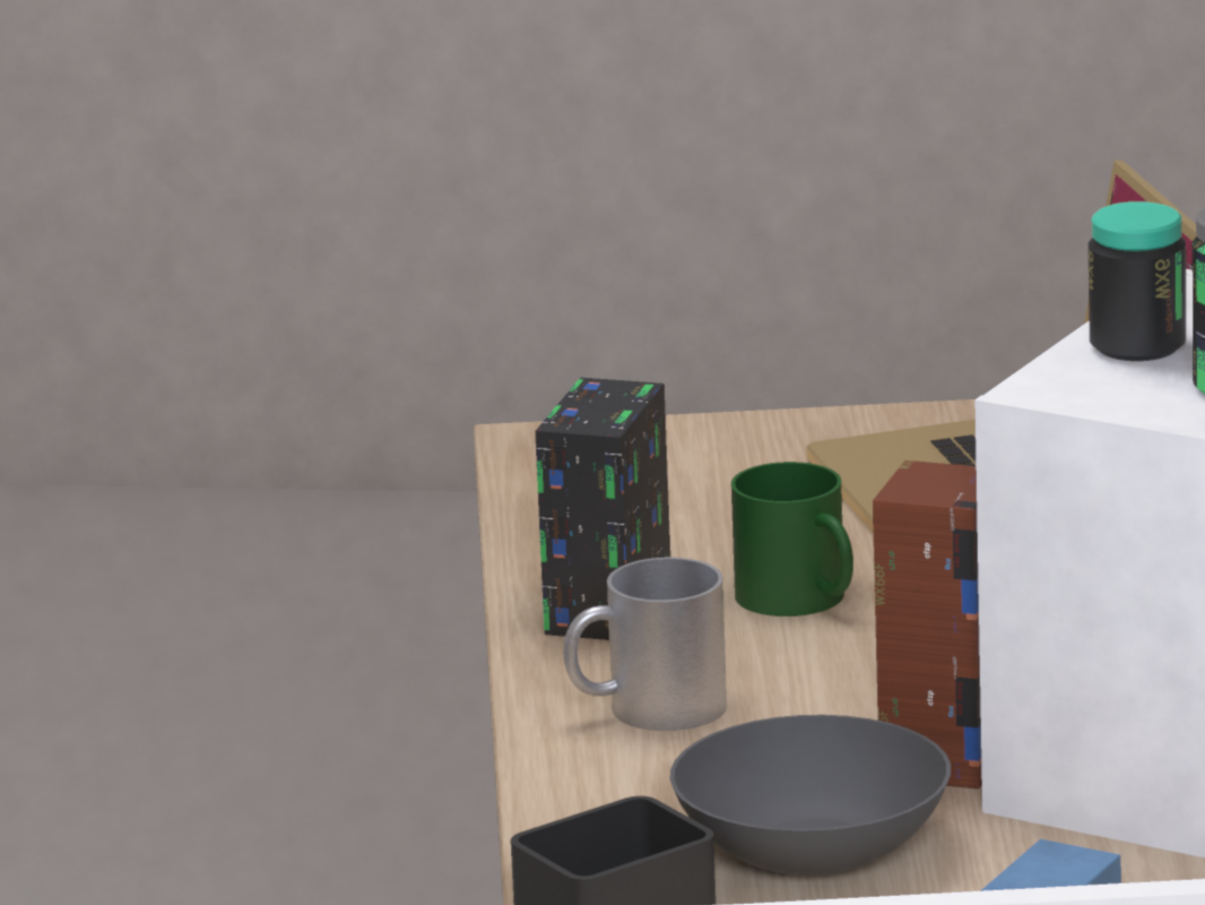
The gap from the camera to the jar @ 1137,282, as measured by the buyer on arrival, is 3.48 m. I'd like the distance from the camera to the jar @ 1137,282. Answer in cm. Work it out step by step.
Depth = 348.0 cm, as given
There's nothing to calculate: the depth is 348.0 cm.
